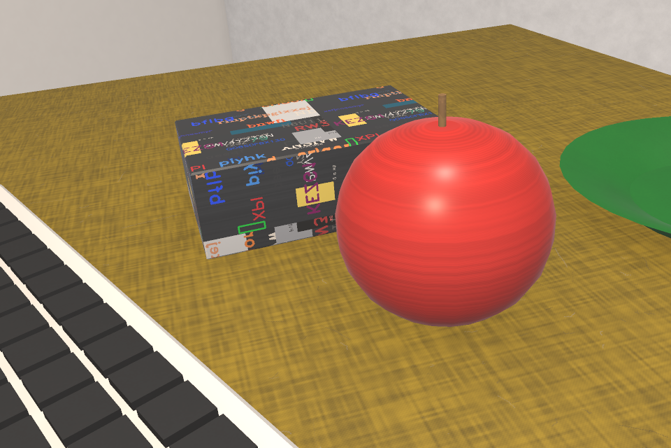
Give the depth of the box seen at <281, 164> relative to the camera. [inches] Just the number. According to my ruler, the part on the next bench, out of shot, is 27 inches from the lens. 10.7
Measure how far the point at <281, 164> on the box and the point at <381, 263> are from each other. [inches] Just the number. 3.5
